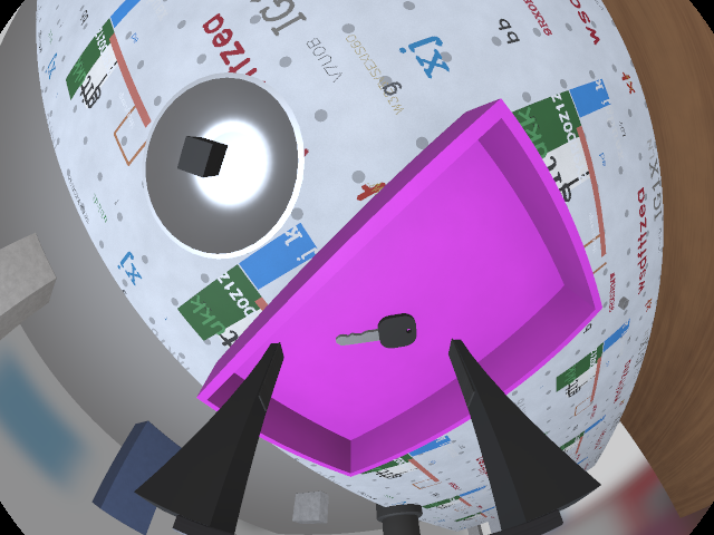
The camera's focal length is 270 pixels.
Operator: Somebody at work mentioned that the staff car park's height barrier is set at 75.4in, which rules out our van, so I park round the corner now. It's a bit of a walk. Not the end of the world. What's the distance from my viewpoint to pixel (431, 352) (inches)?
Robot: 7.6
